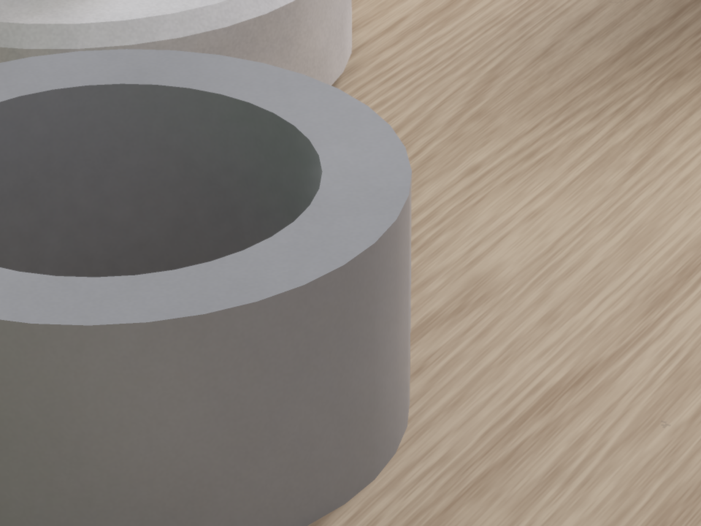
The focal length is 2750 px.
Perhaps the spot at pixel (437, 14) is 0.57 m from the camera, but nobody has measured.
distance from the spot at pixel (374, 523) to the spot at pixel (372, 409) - 0.02 m
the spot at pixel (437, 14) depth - 0.673 m
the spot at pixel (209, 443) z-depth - 0.46 m
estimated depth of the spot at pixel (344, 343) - 0.469 m
